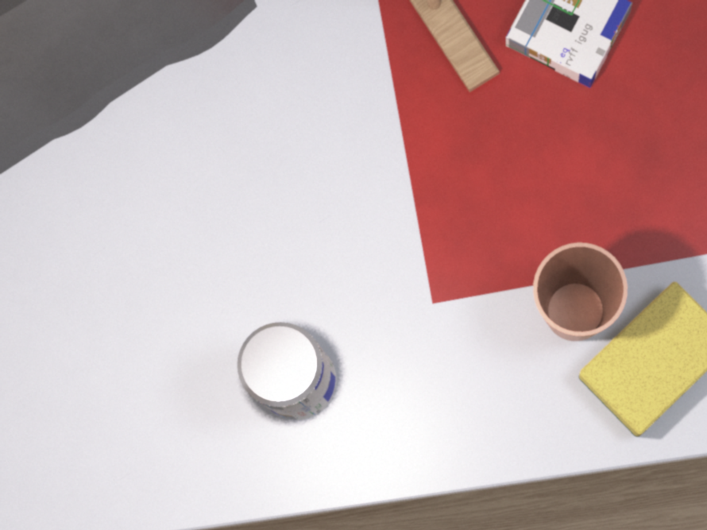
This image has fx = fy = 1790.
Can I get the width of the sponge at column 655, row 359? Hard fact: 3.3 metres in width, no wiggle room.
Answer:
I think there's been a mix-up: it looks like 0.07 metres, not 3.3 metres.
